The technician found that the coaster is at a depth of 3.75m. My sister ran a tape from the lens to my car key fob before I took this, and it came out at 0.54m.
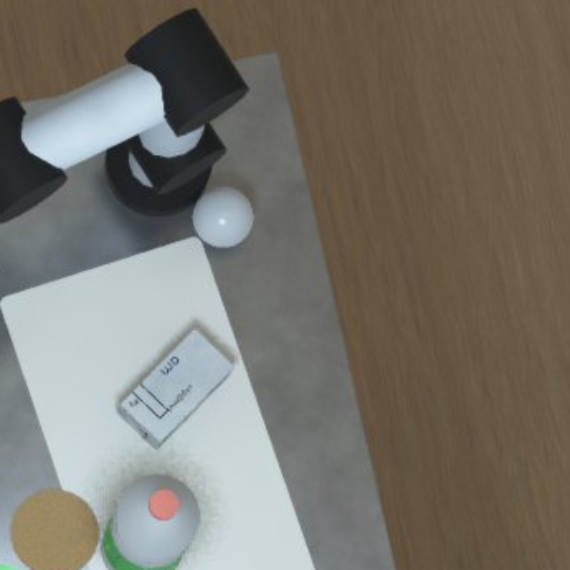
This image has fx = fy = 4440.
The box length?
0.1m
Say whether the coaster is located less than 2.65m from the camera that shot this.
No
